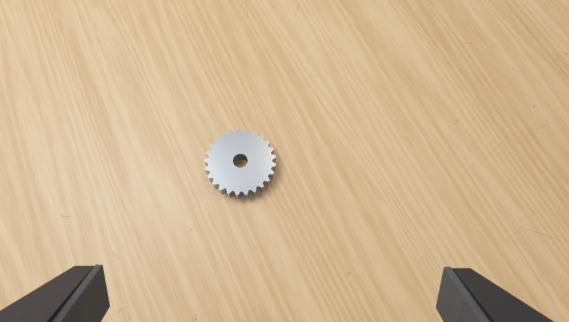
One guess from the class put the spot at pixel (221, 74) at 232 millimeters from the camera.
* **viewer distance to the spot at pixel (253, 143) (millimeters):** 195
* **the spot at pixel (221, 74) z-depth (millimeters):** 219
